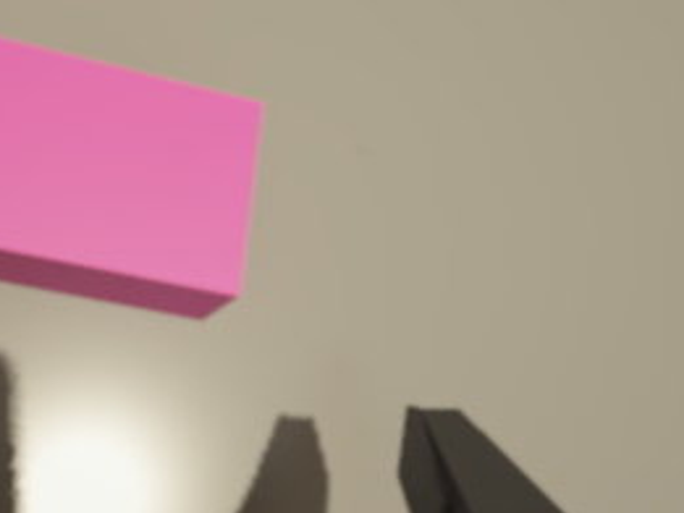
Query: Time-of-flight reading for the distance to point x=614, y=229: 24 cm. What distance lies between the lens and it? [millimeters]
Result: It's 240 millimeters, as stated.
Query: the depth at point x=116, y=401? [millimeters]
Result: The depth is 171 millimeters.
